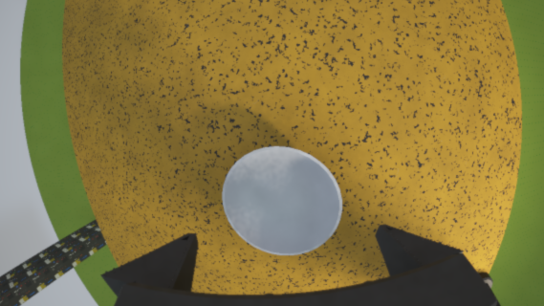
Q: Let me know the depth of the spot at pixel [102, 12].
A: roughly 27.3cm
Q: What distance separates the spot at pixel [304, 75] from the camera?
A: roughly 23.3cm
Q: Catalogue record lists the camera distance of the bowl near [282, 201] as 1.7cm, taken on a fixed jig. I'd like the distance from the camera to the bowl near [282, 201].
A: About 27.1cm, going by the photo. Is 1.7cm a typo?
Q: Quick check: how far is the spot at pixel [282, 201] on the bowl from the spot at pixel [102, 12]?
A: roughly 48.3cm
